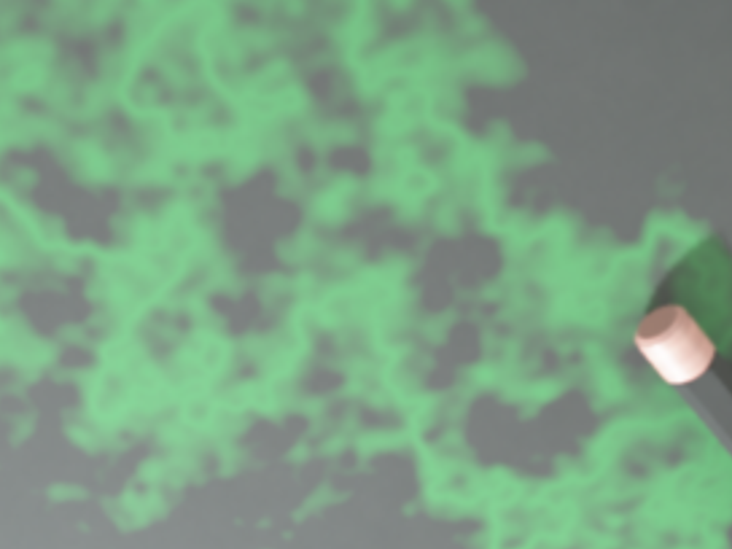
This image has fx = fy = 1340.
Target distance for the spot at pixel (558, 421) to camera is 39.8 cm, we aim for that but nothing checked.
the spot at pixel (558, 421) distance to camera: 25.4 cm
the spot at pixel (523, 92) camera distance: 22.6 cm
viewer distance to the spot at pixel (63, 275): 23.6 cm
